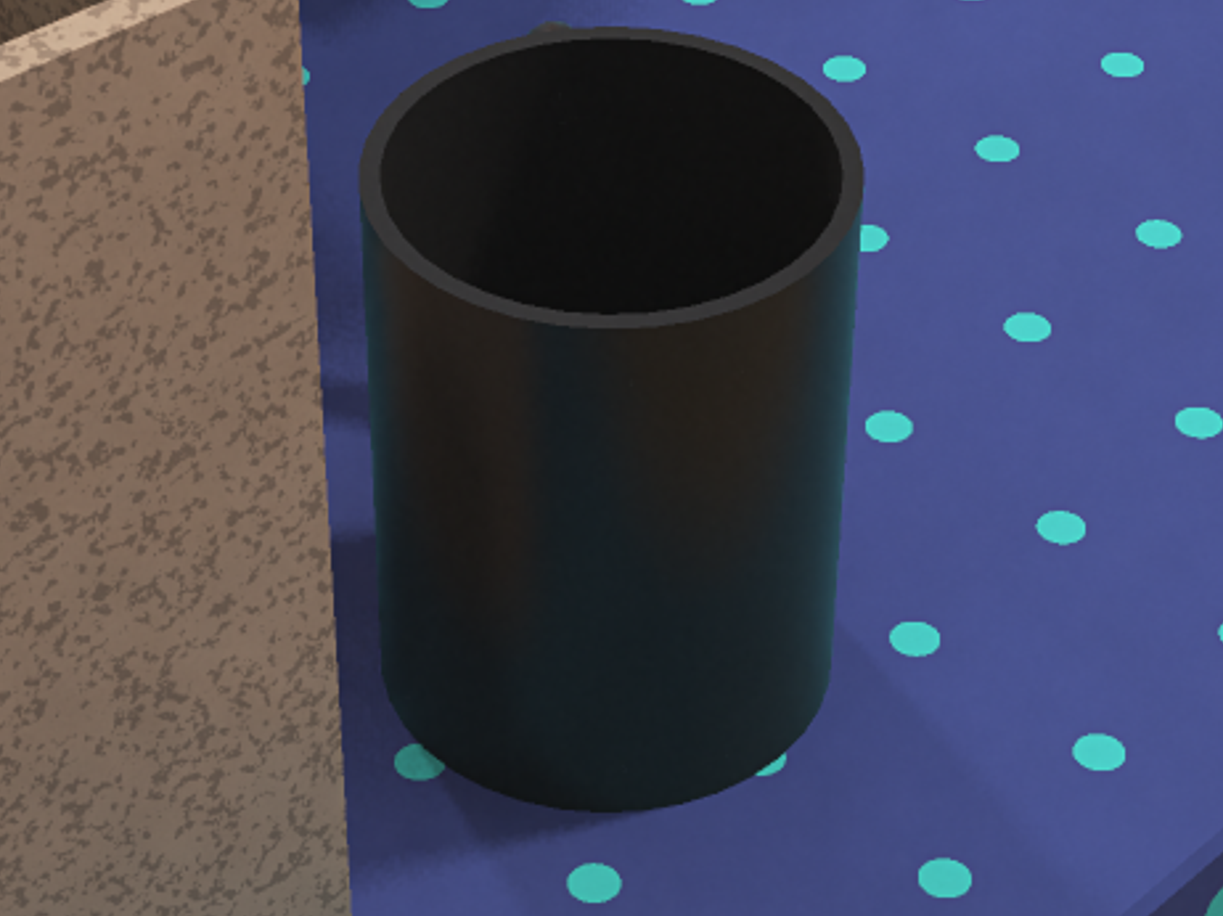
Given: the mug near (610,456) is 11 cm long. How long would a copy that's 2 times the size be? 22 cm.
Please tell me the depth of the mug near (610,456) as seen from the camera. 49.9 cm.
